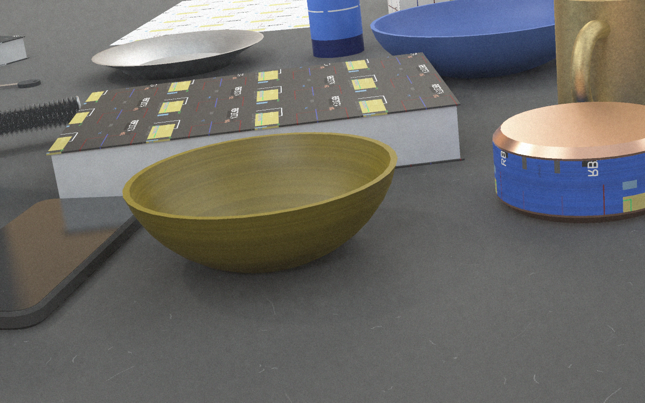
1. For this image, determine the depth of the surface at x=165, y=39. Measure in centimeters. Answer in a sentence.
It's roughly 97.4 cm from the lens.
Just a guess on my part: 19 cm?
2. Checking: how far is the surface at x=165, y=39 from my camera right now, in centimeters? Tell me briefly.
Somewhere near 97.4 cm.
